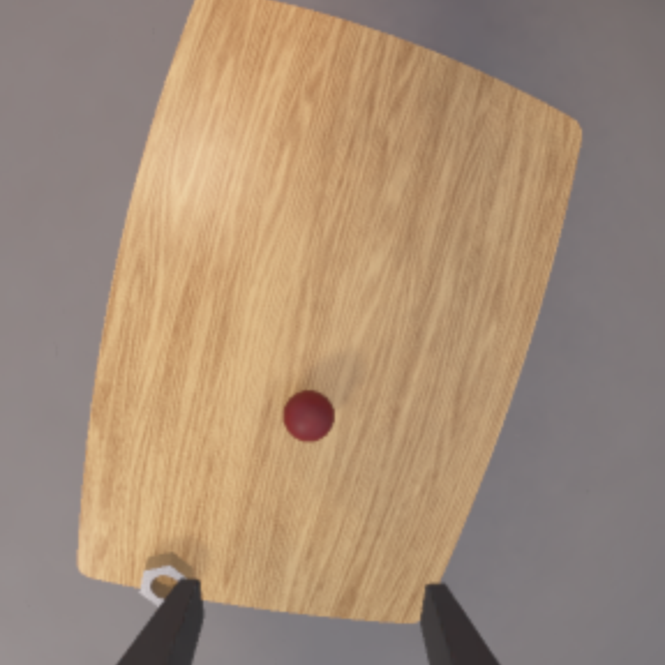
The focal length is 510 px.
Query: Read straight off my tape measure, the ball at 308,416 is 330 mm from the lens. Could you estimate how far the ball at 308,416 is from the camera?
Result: 330 mm
